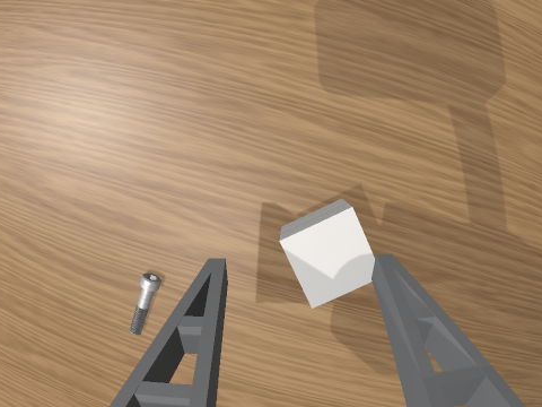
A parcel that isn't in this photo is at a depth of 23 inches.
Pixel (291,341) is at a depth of 6.6 inches.
